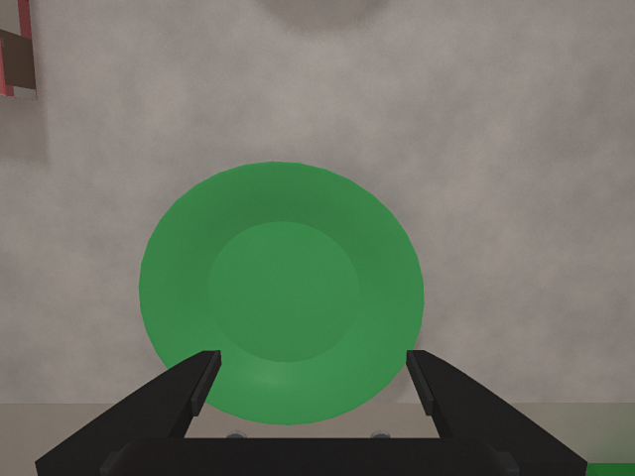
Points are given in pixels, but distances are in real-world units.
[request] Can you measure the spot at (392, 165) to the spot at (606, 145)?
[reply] 14.6 centimetres
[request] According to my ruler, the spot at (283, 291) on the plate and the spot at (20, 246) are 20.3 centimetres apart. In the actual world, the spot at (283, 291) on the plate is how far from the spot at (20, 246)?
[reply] 20.3 centimetres
